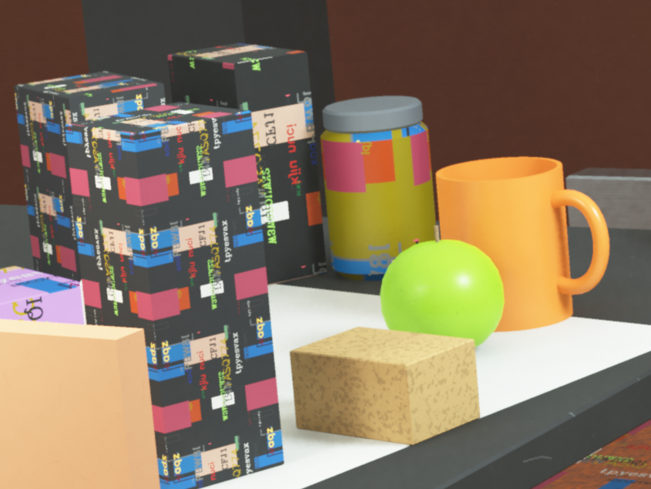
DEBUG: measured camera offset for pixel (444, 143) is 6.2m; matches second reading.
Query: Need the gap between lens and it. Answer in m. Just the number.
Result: 6.2
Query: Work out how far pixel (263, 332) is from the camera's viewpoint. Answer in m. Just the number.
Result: 1.91
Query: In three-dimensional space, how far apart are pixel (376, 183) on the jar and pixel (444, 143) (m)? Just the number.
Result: 3.76
